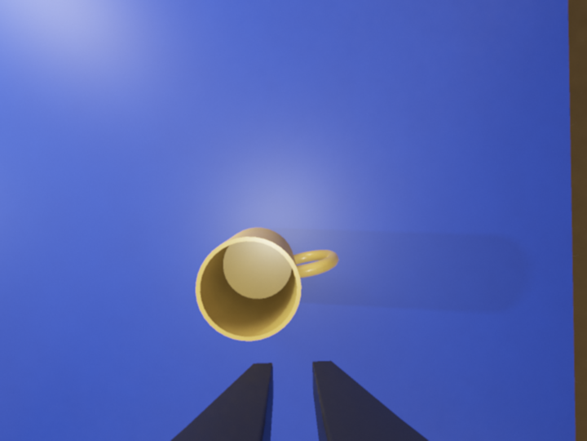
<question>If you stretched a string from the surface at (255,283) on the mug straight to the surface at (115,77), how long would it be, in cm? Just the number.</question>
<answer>24.7</answer>
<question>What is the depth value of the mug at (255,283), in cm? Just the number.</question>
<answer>33.6</answer>
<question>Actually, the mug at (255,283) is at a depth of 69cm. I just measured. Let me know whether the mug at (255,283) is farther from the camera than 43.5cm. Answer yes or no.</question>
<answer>Yes.</answer>
